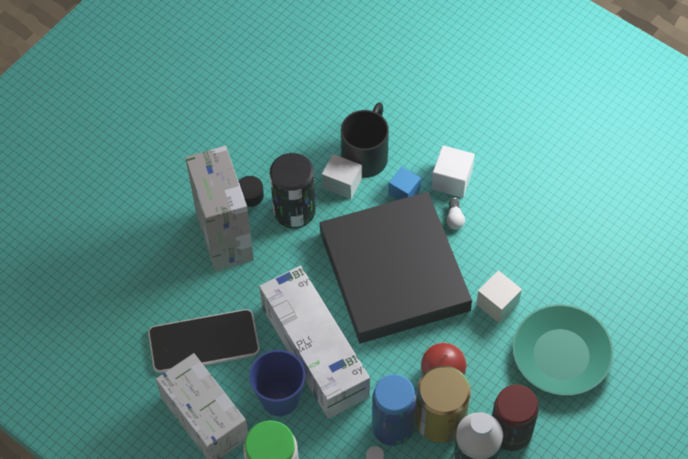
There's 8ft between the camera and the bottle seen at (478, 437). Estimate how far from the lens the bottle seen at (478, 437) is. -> The depth is 8ft.
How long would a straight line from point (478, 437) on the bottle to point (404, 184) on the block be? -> Straight line: 2ft.
